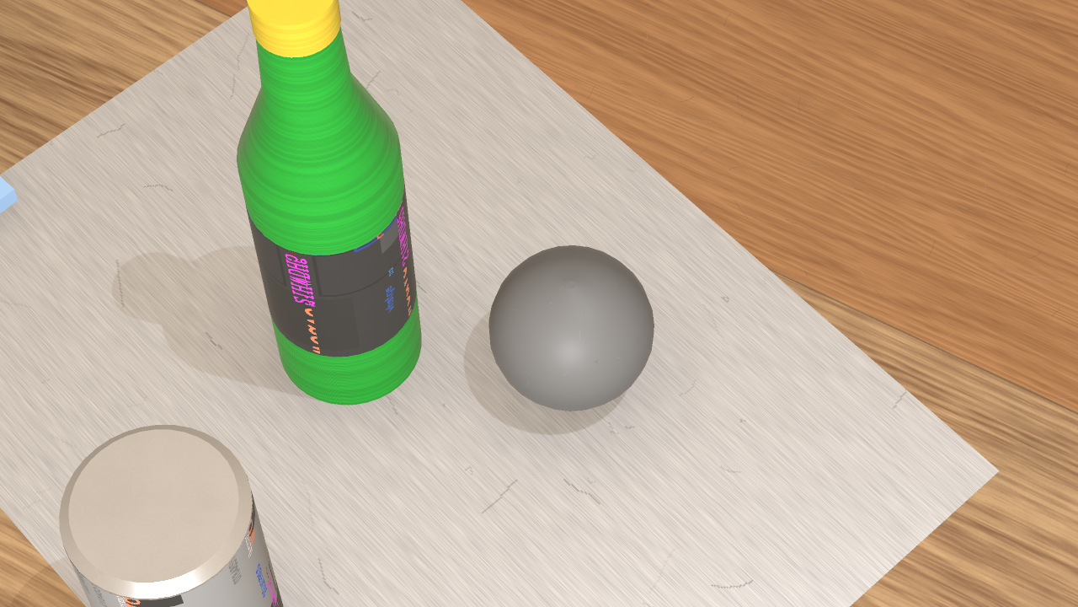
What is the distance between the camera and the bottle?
79 cm
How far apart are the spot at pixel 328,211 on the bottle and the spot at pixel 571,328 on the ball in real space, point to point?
11.8 cm
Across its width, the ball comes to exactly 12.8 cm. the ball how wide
12.8 cm
